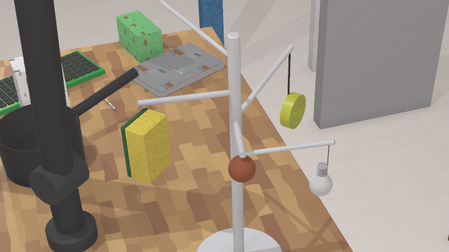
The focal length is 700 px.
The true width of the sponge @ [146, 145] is 2.5 inches.
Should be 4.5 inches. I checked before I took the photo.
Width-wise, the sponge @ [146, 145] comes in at 4.5 inches.
